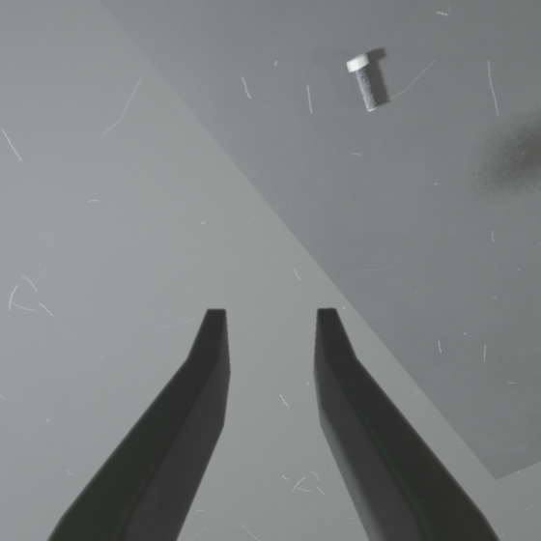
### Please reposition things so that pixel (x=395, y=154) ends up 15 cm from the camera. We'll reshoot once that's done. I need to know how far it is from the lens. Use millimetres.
171

